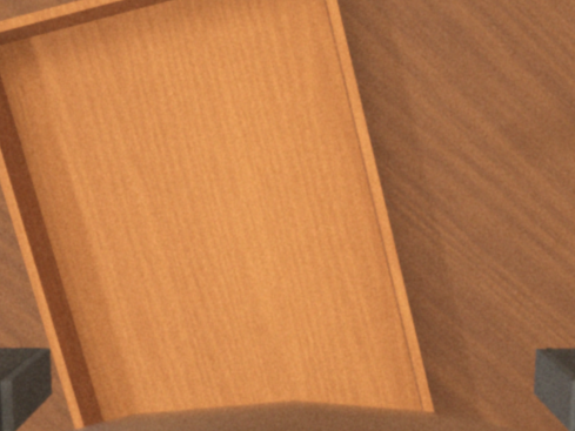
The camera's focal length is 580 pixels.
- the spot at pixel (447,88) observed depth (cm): 24.6
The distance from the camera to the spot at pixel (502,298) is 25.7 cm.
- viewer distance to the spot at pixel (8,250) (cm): 26.7
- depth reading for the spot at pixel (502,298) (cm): 25.7
